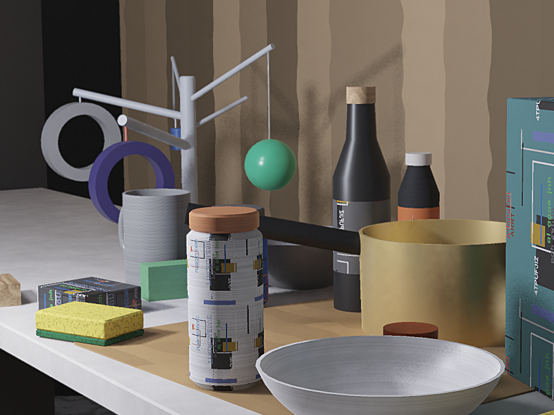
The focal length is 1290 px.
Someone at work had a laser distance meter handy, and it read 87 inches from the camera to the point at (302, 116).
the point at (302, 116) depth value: 87 inches
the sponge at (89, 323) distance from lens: 50.2 inches
